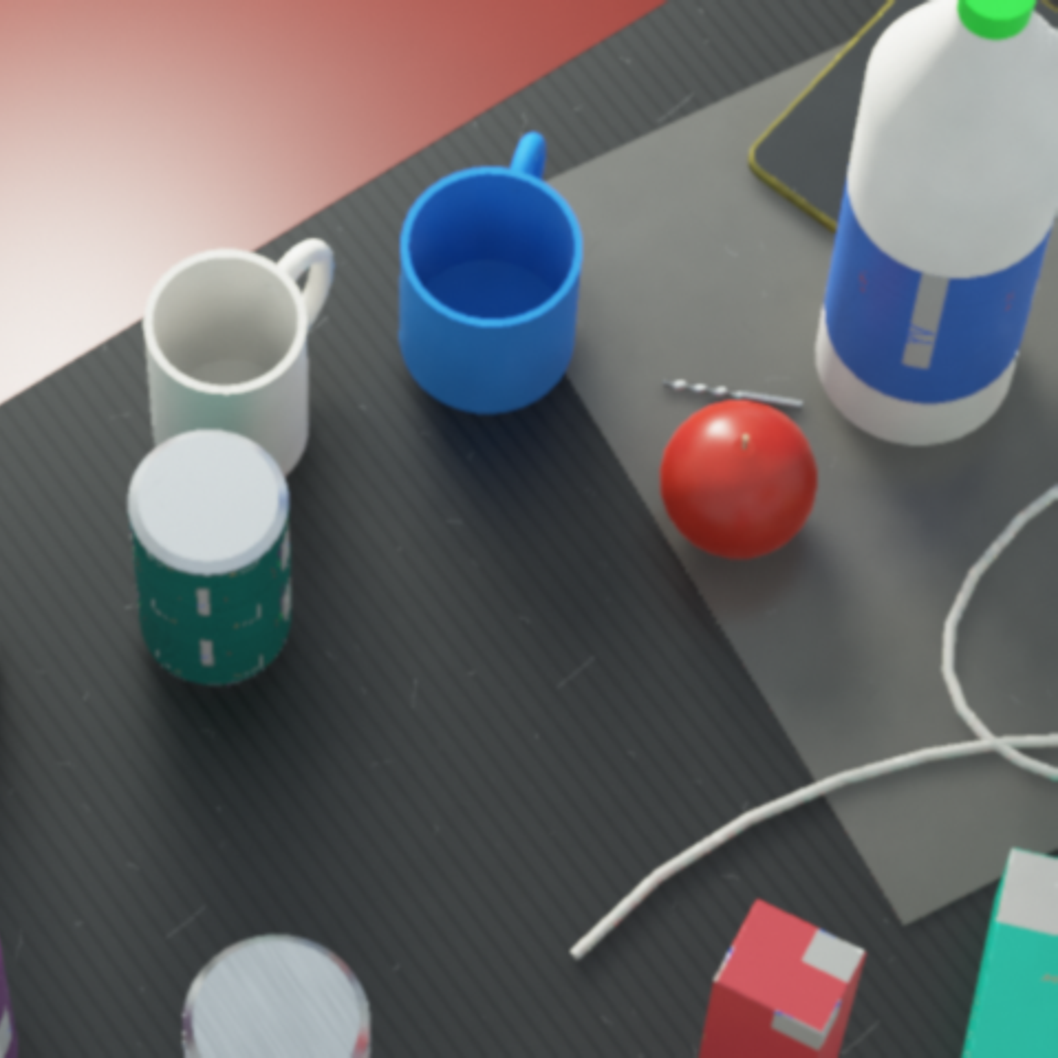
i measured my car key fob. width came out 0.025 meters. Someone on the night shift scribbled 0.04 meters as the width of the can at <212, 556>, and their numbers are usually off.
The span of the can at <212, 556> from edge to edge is 0.06 meters.
